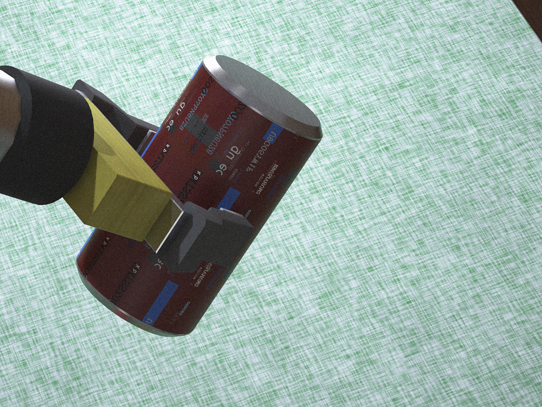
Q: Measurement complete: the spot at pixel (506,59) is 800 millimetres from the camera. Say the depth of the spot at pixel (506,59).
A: 800 millimetres.
